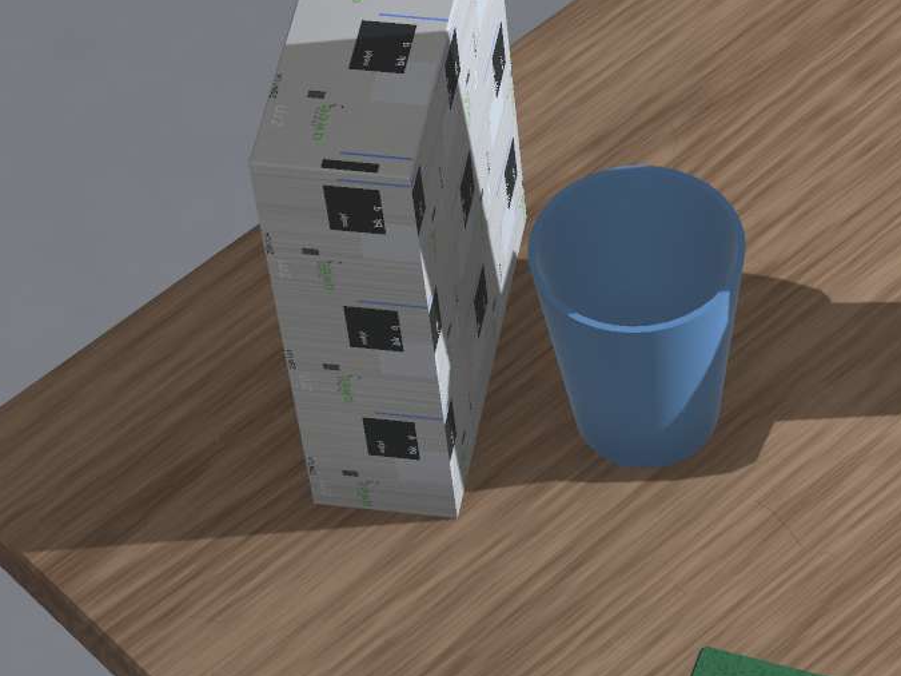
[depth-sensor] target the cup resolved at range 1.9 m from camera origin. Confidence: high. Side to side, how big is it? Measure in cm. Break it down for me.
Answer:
Depth ≈ 190.0 cm (from the question)
Edges: (553, 342), (738, 286)
Span in the image = √((738 − 553)² + (342 − 286)²) = 193 px
Focal length ≈ 3460 px
True span = depth × span in the image ÷ focal length = 190.0 × 193 ÷ 3460 = 10.6 cm
